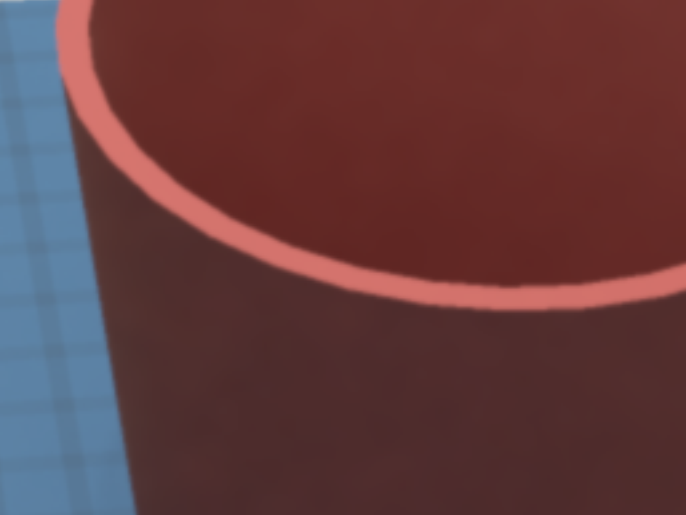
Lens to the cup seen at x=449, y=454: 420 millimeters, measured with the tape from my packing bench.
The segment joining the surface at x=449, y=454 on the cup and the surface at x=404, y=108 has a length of 78 millimeters.
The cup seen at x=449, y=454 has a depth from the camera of 420 millimeters.
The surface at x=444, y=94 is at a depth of 488 millimeters.
